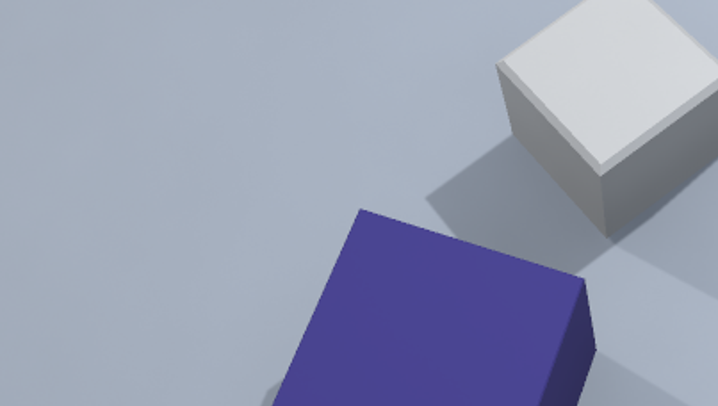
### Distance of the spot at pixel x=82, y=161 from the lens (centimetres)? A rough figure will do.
30

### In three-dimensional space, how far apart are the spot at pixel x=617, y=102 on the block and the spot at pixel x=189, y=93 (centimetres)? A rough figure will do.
13

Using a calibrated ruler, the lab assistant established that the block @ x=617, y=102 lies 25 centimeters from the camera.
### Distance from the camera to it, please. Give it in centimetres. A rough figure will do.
25

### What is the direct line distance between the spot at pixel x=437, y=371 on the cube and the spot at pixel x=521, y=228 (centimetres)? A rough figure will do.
7

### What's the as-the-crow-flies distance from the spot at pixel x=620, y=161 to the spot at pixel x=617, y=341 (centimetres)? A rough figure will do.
5

